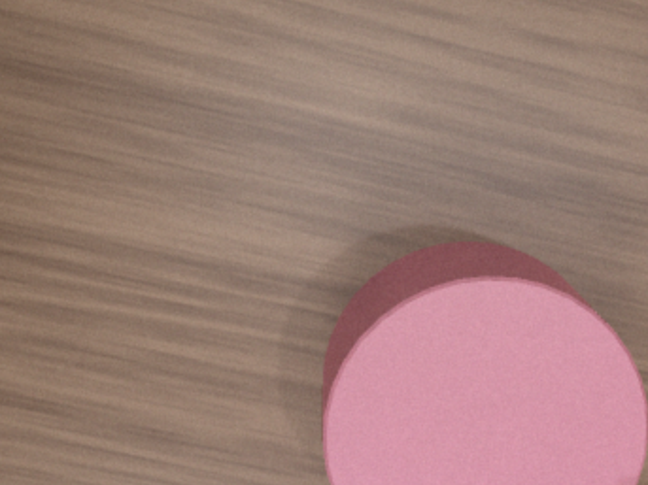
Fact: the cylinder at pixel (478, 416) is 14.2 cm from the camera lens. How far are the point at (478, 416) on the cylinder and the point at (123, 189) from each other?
5.9 cm

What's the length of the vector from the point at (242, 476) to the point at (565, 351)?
I get 5.6 cm.

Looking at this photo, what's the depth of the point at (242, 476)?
The depth is 16.9 cm.

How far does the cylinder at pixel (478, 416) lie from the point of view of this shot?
The depth is 14.2 cm.

